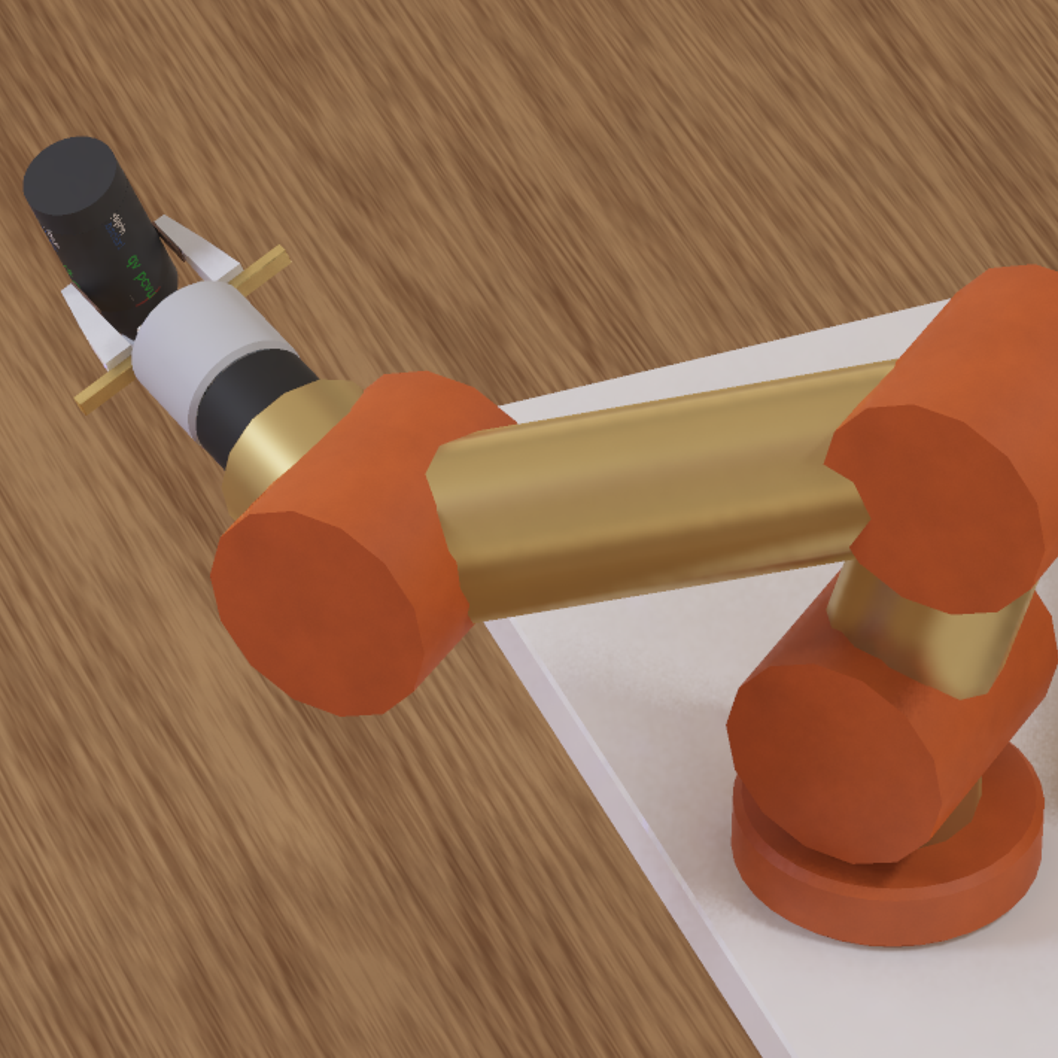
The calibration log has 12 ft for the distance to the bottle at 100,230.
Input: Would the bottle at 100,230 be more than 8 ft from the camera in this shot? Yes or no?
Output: yes
